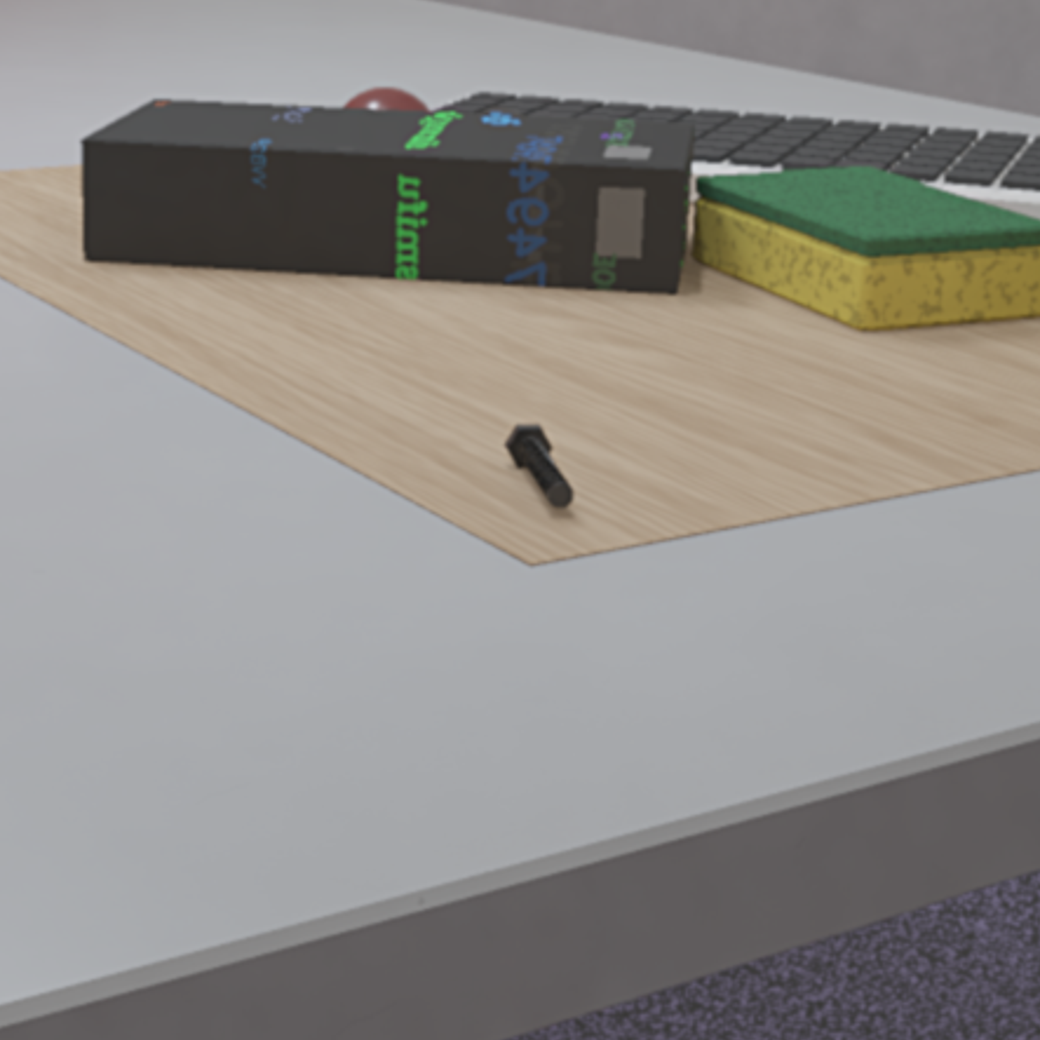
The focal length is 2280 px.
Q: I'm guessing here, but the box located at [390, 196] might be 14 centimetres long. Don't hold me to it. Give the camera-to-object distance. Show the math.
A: True size ≈ 18.4 cm
Endpoints: (83, 181), (688, 209)
Size in the image = √((688 − 83)² + (209 − 181)²) = 606 px
Distance from the camera = focal length × true size / size in the image = 2280 × 18.4 / 606 = 69.2 cm
